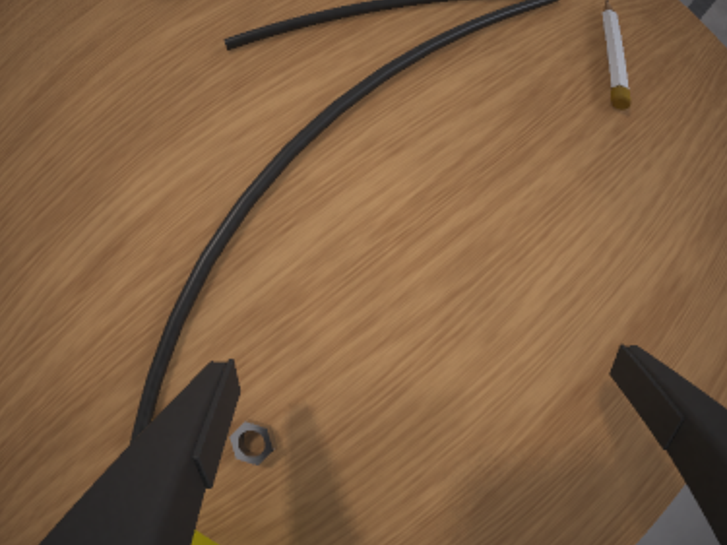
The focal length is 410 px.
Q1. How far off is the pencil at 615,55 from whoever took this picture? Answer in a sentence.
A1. The scene depth at the pencil at 615,55 is 0.154 m.

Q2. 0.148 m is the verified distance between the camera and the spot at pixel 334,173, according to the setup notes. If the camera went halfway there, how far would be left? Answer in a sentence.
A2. It works out to 0.074 m.

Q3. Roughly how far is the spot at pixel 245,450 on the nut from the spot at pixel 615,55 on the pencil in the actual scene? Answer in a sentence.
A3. The direct distance between the spot at pixel 245,450 on the nut and the spot at pixel 615,55 on the pencil works out to 0.238 m.

